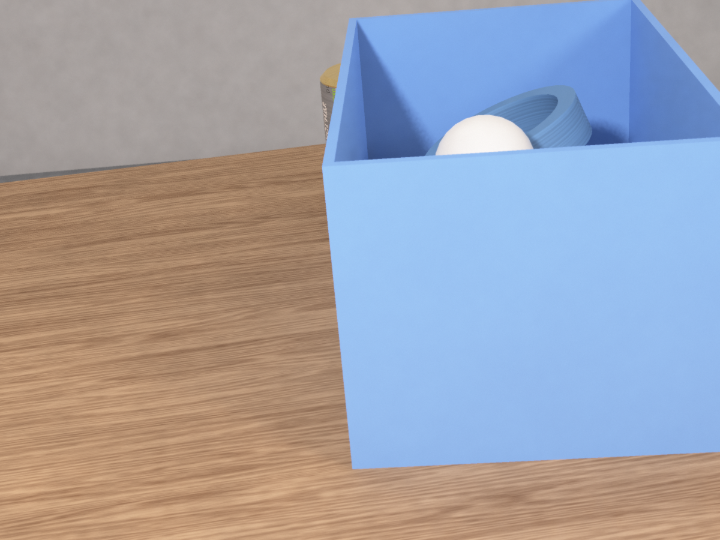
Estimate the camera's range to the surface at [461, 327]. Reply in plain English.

Roughly 569 mm.

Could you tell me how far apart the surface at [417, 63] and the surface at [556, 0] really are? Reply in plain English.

My estimate is 2299 mm.

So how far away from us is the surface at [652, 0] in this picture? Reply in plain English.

The depth is 3001 mm.

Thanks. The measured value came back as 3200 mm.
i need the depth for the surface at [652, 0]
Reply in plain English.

The answer is 3200 mm.

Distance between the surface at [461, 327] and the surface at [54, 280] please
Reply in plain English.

It comes to 427 mm.

